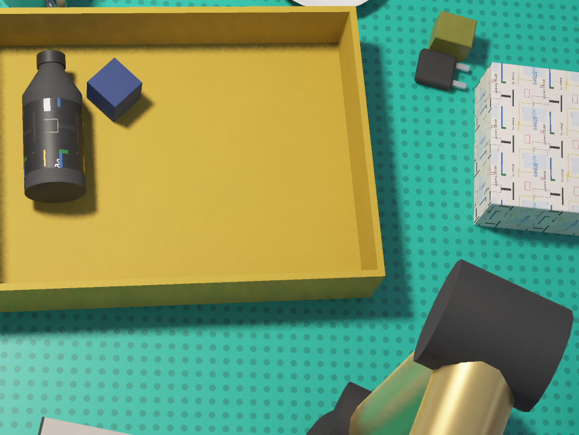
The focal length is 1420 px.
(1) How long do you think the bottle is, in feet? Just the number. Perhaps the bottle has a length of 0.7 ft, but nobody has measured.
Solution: 0.5
